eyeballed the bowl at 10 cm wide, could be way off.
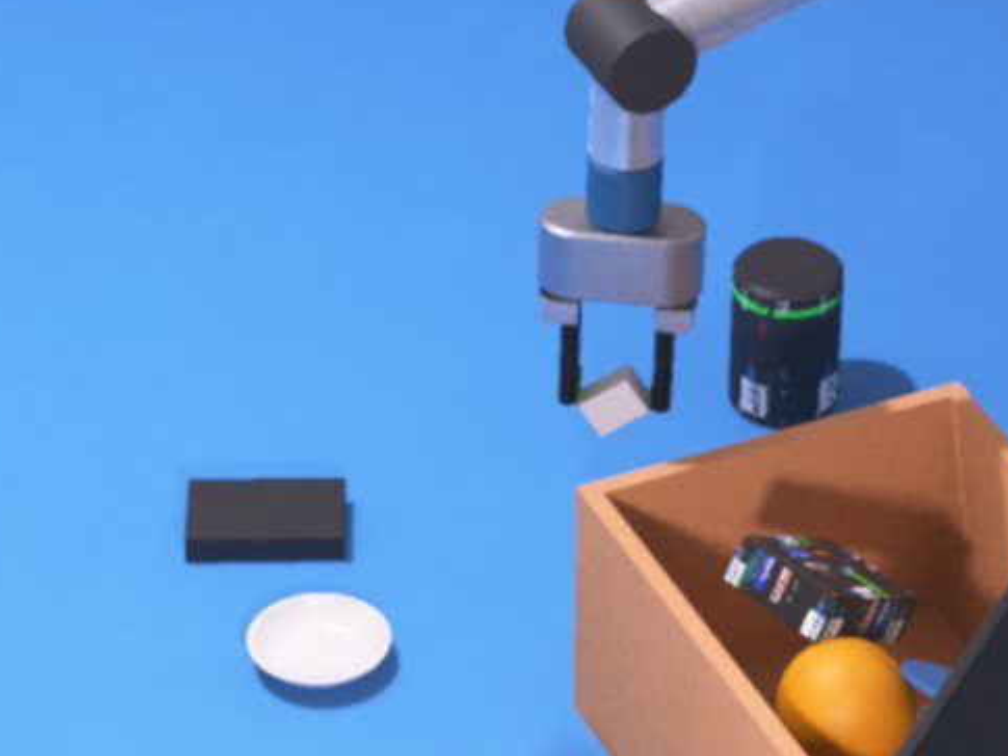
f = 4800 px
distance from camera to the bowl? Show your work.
True size ~ 8.7 cm
Edges: (248, 640), (389, 640)
Apparent size = 389 - 248 = 141 px
Distance = focal length * true size / apparent size = 4800 * 8.7 / 141 = 296.2 cm
